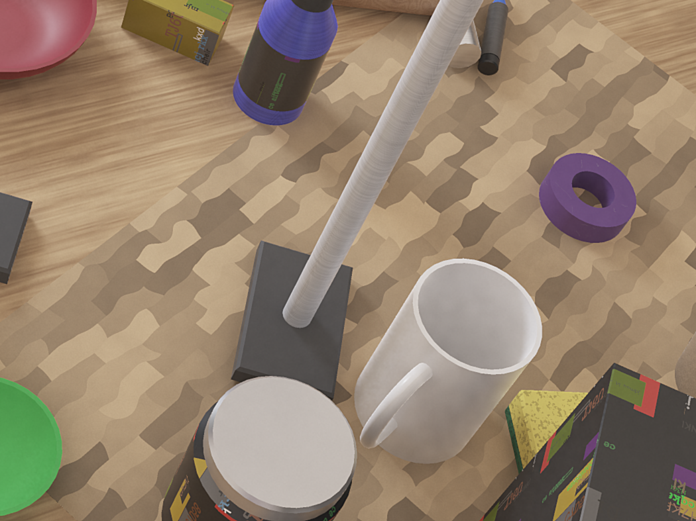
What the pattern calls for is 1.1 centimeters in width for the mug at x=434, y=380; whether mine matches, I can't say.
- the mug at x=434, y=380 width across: 7.5 centimeters.
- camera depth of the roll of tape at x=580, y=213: 107.9 centimeters.
